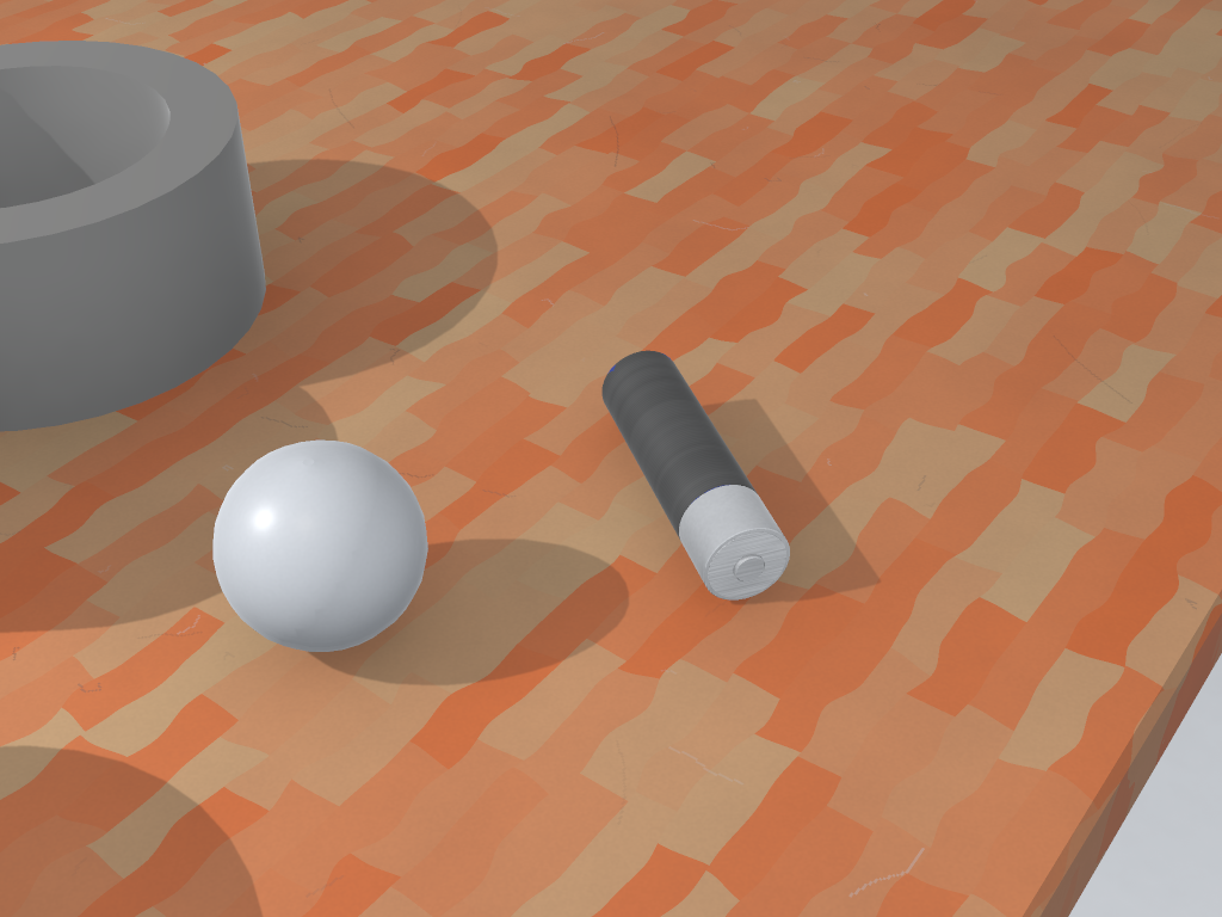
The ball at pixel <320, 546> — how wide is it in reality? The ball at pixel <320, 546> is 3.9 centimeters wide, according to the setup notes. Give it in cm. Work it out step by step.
Actual span ≈ 3.9 cm (from the question)
There's nothing to calculate: the width is 3.9 cm.
